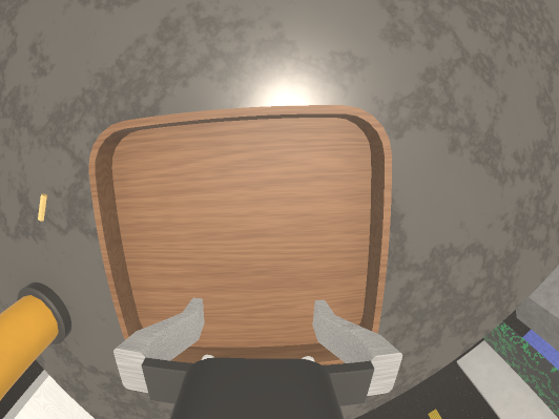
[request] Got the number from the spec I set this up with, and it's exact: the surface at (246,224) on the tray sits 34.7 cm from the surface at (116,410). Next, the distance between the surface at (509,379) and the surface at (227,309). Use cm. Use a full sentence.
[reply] The direct distance between the surface at (509,379) and the surface at (227,309) works out to 146.7 cm.
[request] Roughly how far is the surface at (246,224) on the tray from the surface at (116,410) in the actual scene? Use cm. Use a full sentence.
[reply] A string stretched from the surface at (246,224) on the tray to the surface at (116,410) would measure 34.7 cm.
